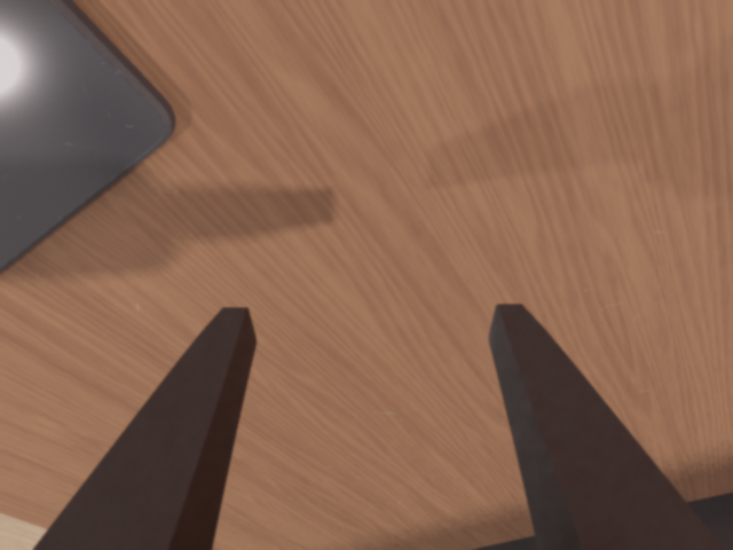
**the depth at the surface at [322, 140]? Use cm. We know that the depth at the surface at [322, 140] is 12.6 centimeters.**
12.6 centimeters.

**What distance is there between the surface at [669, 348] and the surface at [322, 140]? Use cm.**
Around 16.8 centimeters.

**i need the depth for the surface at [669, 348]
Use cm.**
Around 18.9 centimeters.

